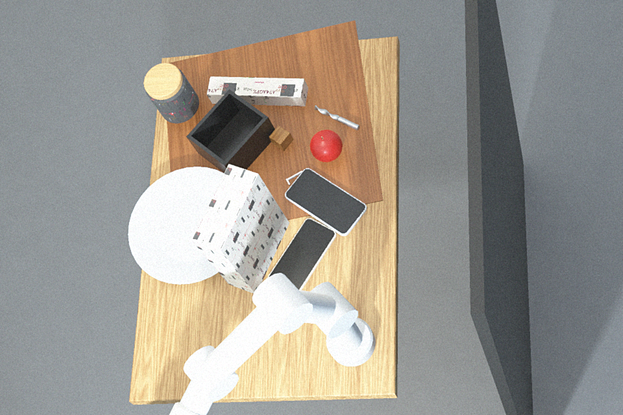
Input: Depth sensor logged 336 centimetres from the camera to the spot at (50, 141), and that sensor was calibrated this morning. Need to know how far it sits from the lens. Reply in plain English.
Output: Measured from the camera, the spot at (50, 141) is 336 centimetres away.
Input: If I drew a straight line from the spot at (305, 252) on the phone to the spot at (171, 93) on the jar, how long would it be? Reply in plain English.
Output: The Euclidean distance from the spot at (305, 252) on the phone to the spot at (171, 93) on the jar measures 42 centimetres.
